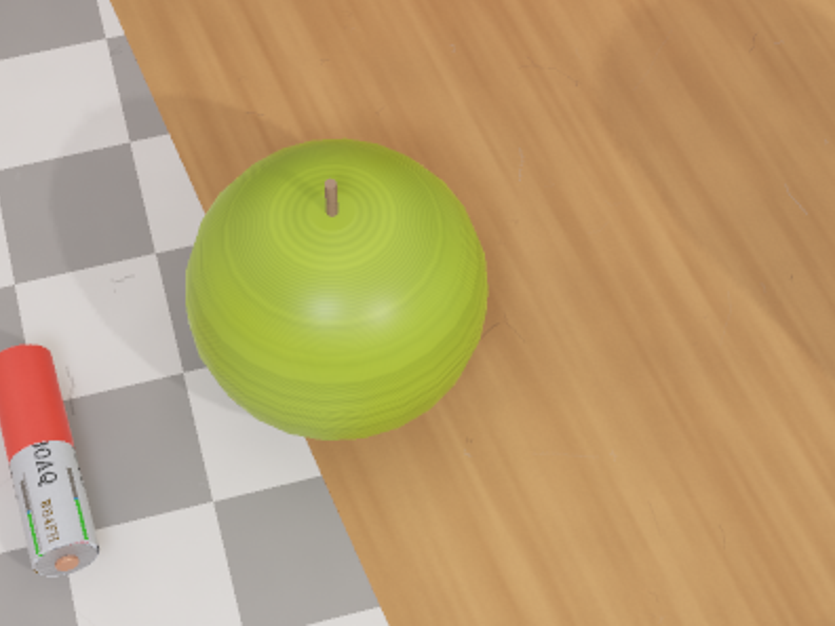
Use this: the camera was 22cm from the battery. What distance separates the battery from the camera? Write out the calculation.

Depth = 22.0 cm (as stated)
No estimate is needed, so the answer is 22.0 cm.
